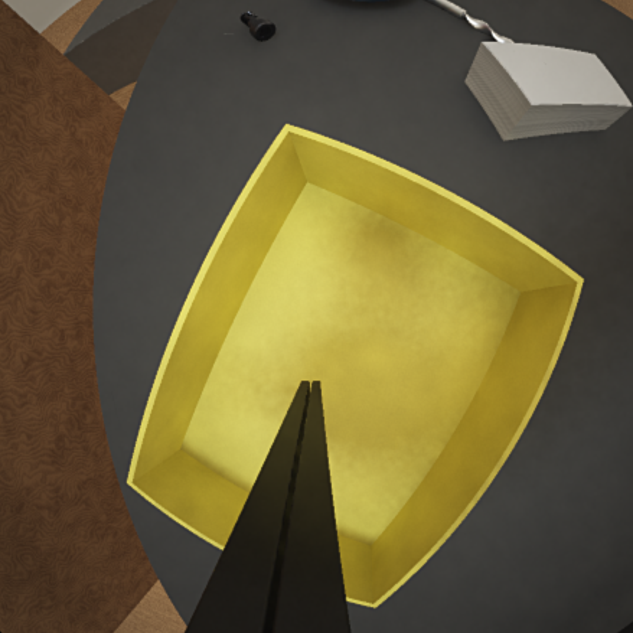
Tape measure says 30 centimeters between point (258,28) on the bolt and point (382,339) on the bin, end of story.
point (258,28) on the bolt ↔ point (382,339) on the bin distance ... 30 centimeters
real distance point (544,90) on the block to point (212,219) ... 26.4 centimeters
